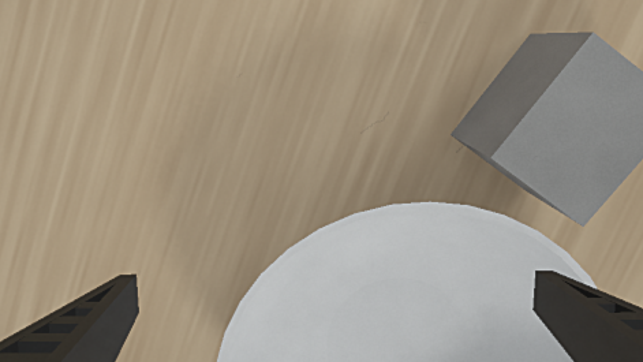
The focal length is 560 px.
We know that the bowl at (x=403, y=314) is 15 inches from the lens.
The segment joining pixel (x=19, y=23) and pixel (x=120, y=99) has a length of 2.9 inches.
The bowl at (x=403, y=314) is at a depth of 15 inches.
